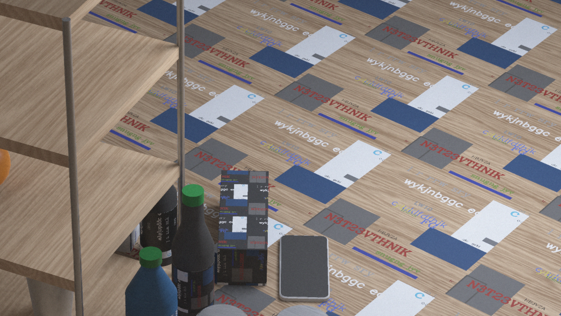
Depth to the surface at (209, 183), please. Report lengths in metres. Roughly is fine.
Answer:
About 2.9 metres.
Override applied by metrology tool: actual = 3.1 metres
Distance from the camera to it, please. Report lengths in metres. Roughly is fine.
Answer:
3.1 metres.
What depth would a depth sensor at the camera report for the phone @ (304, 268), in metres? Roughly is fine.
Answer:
About 2.9 metres.
